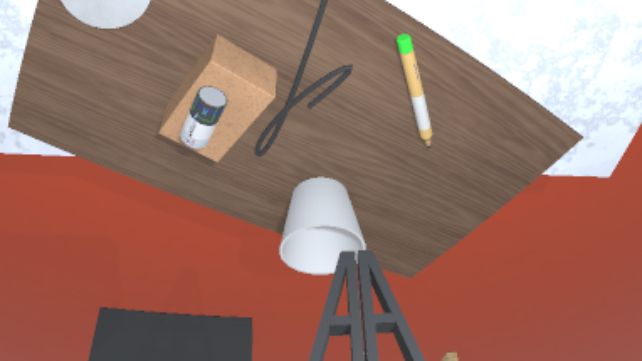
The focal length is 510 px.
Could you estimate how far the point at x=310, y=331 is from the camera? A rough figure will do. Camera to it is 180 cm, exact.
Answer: 180 cm
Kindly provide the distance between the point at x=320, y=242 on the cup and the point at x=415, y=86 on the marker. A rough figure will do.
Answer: 18 cm
